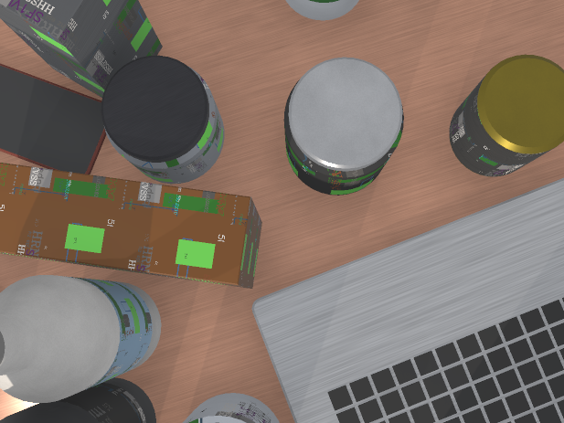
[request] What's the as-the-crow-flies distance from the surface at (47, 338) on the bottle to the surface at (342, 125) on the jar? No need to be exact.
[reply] roughly 25 centimeters
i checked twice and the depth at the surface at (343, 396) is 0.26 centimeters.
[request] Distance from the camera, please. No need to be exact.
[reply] I think there's been a mix-up: it looks like 61 centimeters, not 0.26 centimeters.
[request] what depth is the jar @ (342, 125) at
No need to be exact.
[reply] roughly 53 centimeters
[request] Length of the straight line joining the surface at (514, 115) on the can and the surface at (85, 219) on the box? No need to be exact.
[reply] roughly 31 centimeters
